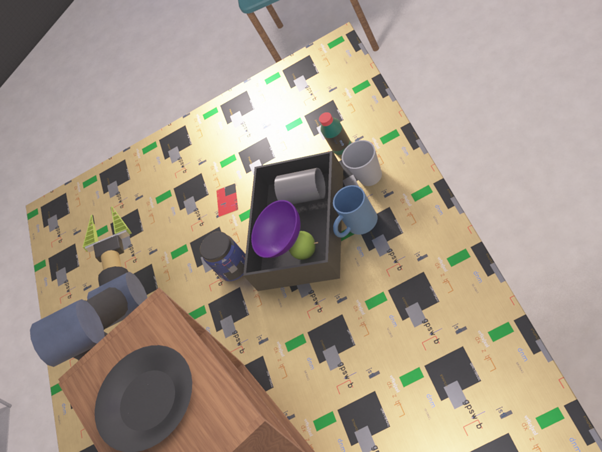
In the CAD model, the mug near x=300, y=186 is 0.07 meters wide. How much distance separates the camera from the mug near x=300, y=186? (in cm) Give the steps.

Physical span ≈ 7.0 cm (your figure)
Opposite edges: (297, 172), (303, 202)
Span in pixels = √((303 − 297)² + (202 − 172)²) = 31 px
Focal length ≈ 840 px
Depth = focal length × physical span / span in pixels = 840 × 7.0 / 31 = 189.7 cm
